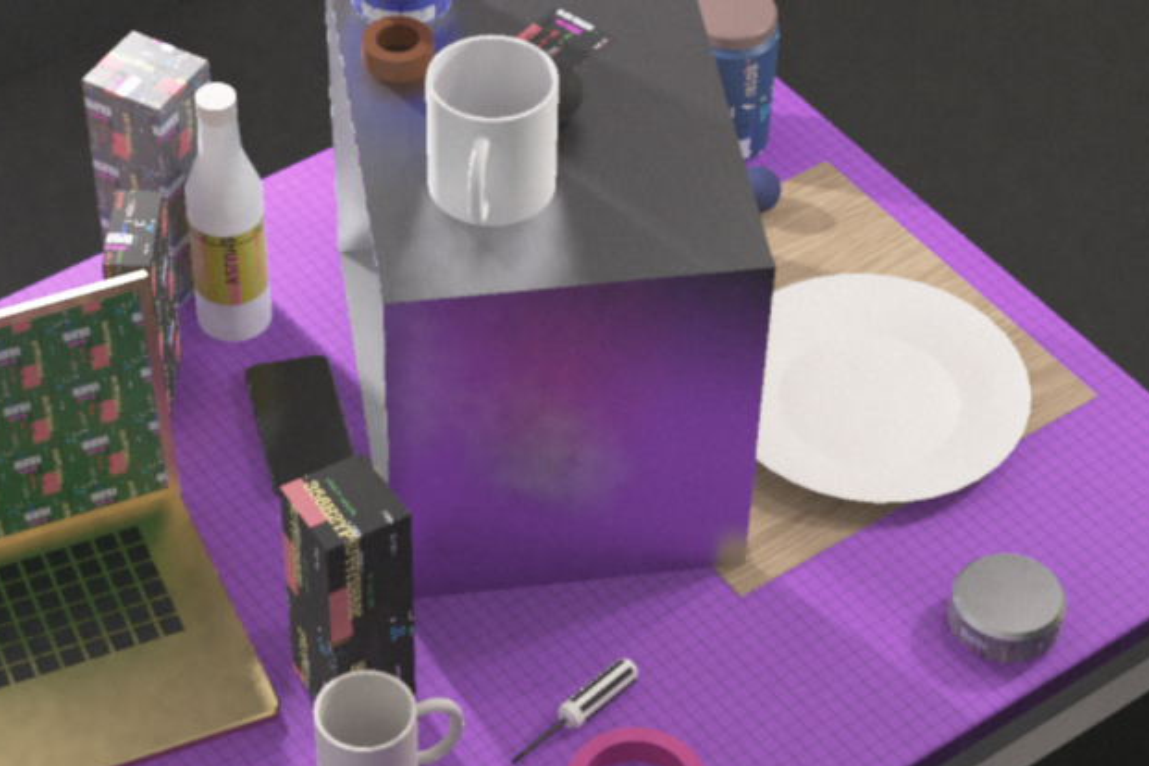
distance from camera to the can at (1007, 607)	220 centimeters
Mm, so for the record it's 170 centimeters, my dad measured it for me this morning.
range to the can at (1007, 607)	170 centimeters
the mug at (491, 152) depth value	154 centimeters
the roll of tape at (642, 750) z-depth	165 centimeters
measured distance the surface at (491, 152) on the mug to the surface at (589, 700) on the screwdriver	32 centimeters
